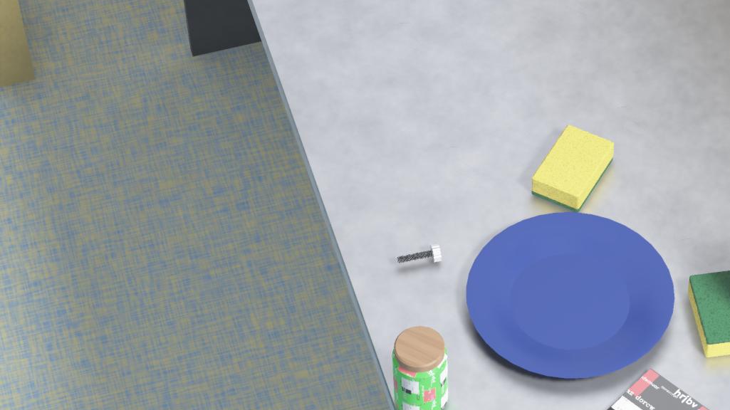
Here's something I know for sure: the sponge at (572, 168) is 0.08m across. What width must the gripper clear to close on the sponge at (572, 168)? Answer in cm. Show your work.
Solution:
Physical span = 8.0 cm, as given
So the width is 8.0 cm.
